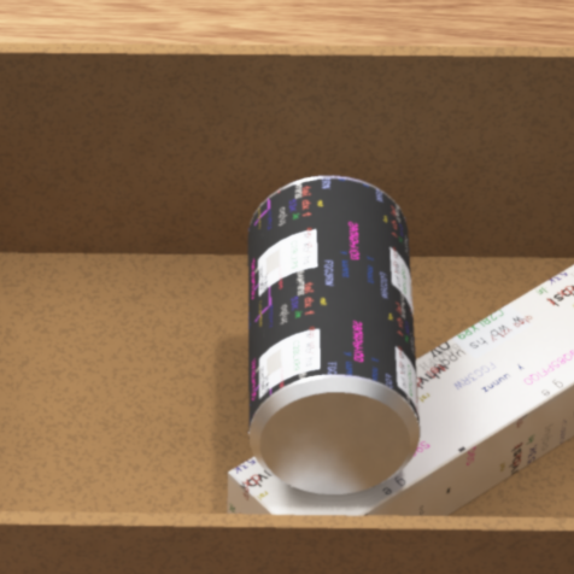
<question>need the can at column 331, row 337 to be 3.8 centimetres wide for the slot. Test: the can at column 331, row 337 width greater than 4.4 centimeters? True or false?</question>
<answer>true</answer>
